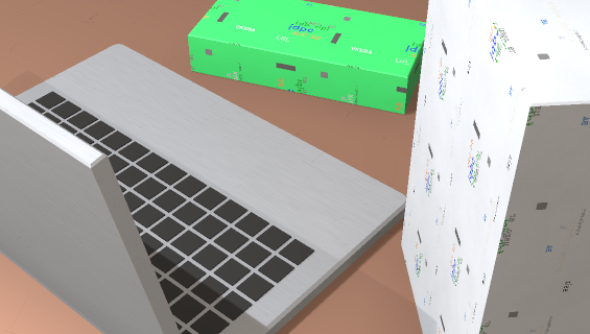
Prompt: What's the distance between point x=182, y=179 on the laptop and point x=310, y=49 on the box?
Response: 157 mm

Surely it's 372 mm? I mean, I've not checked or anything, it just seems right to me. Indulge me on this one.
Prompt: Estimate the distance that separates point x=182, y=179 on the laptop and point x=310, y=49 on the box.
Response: 157 mm

